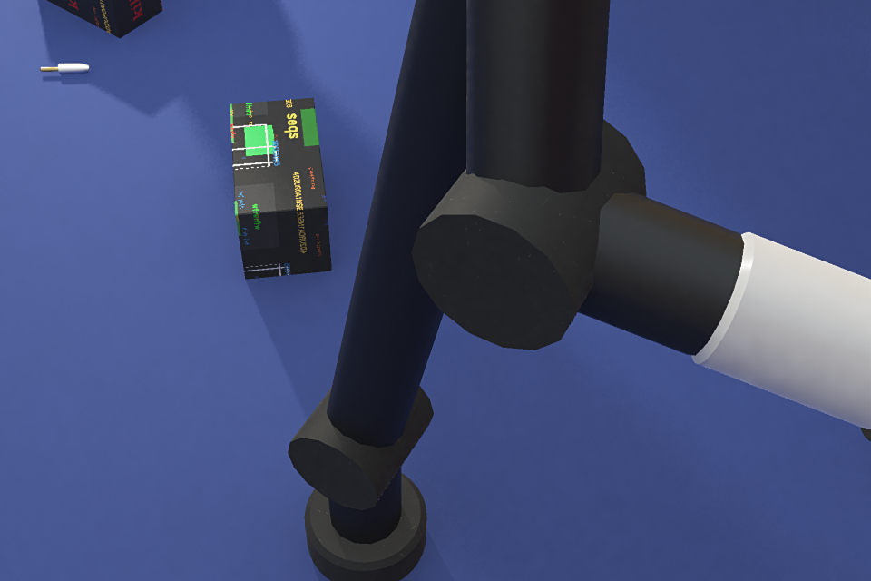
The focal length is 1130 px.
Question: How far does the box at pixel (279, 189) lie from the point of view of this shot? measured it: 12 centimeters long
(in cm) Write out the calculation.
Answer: Real span = 12.0 cm (your figure)
Opposite edges: (272, 100), (286, 274)
Span in pixels = √((286 - 272)² + (274 - 100)²) = 175 px
Distance from the camera = focal length × real span / span in pixels = 1130 × 12.0 / 175 = 77.5 cm
